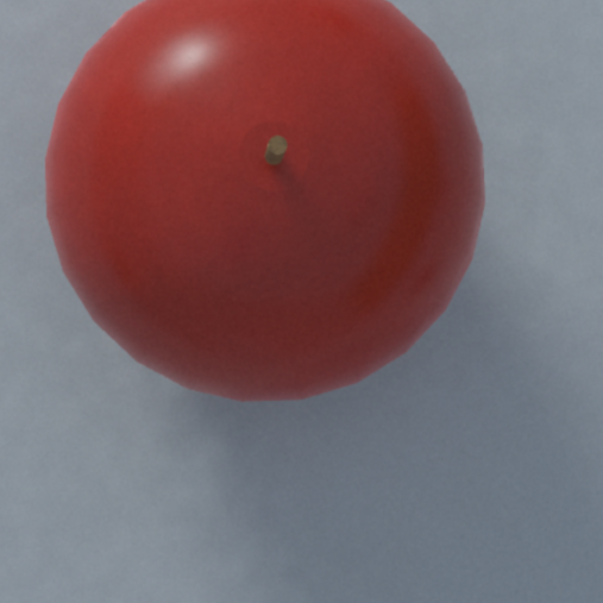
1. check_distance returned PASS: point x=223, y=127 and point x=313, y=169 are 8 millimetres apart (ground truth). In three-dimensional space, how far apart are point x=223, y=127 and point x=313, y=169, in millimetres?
8 millimetres
